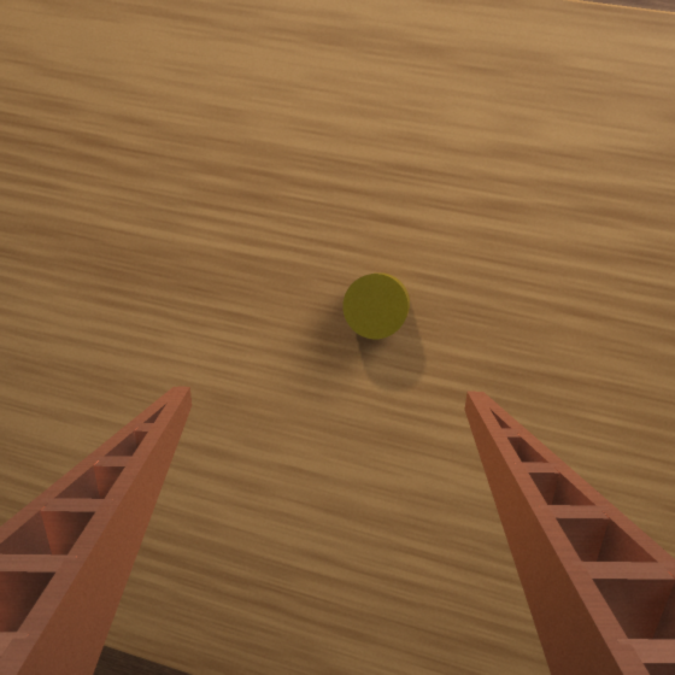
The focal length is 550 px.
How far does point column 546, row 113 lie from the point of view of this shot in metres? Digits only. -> 0.347
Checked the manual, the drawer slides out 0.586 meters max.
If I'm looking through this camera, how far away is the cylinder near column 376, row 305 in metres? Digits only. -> 0.357
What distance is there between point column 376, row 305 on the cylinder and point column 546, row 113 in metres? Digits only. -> 0.162
